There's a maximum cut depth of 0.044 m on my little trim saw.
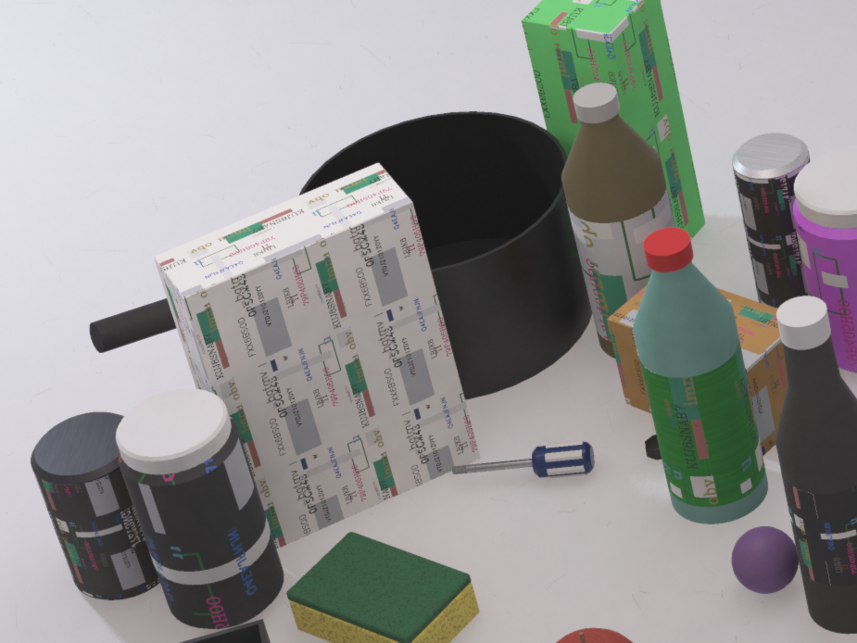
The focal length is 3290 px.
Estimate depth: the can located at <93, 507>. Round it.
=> ~2.2 m
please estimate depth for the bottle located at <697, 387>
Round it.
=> ~2.1 m
